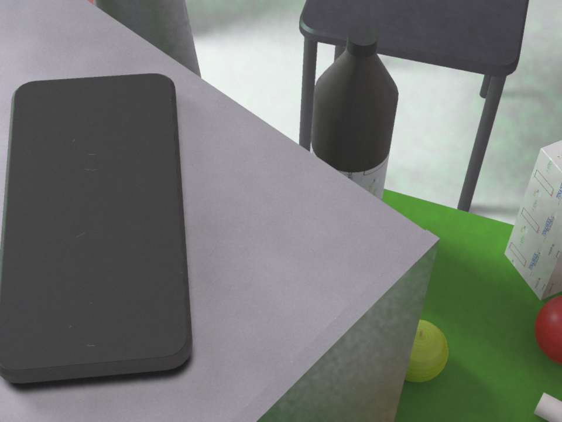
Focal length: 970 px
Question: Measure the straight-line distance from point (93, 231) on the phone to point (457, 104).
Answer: 212.7cm

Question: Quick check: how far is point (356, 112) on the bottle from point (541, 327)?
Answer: 31.5cm

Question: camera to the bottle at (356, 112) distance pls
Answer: 98.4cm

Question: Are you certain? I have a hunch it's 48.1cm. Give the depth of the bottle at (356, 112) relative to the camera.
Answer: 98.4cm

